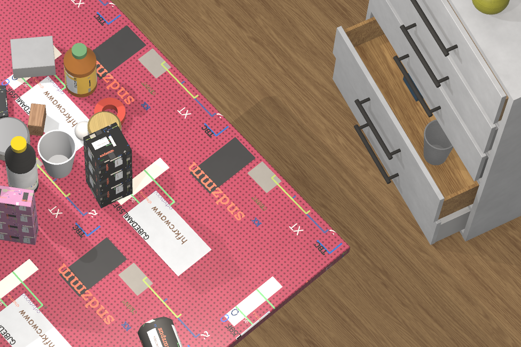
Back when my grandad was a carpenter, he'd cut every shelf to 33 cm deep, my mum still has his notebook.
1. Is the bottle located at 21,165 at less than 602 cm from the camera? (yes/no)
yes
